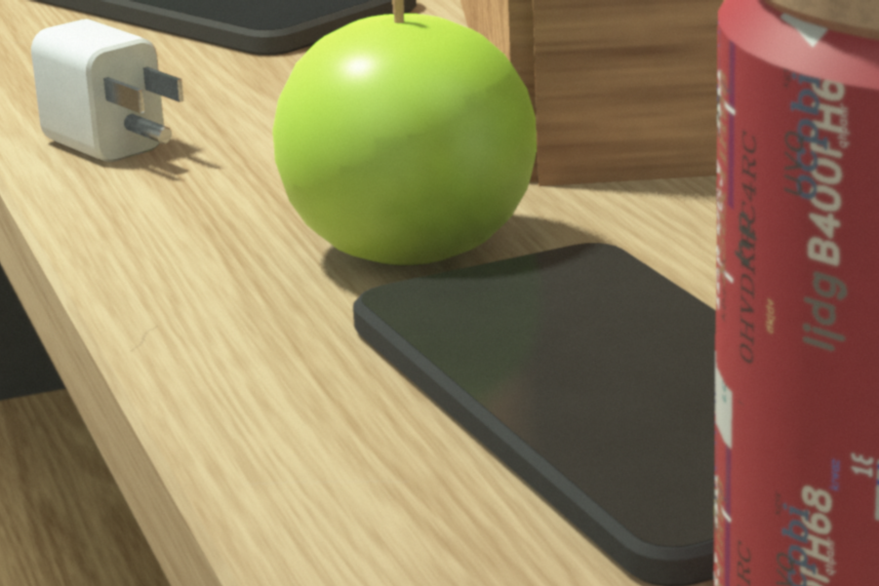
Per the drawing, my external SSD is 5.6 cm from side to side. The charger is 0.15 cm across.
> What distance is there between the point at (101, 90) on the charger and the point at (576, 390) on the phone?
That's roughly 21.2 cm.
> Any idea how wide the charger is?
I think there's been a mix-up: it looks like 3.7 cm, not 0.15 cm.
